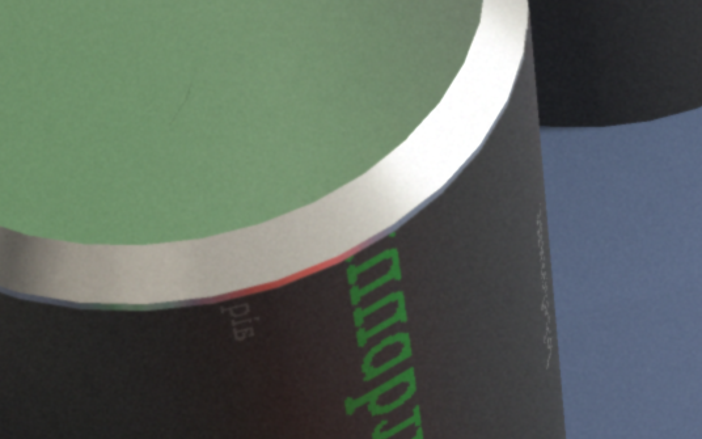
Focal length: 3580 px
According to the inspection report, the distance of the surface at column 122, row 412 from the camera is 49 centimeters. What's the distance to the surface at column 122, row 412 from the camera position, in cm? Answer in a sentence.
The distance between the lens and the surface at column 122, row 412 is 49 centimeters.
